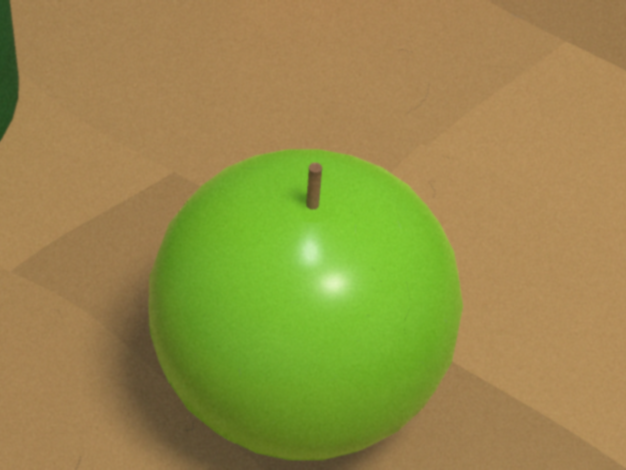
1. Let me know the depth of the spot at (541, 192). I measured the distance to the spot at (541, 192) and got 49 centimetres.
49 centimetres
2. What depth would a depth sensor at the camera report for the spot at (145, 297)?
approx. 45.3 centimetres
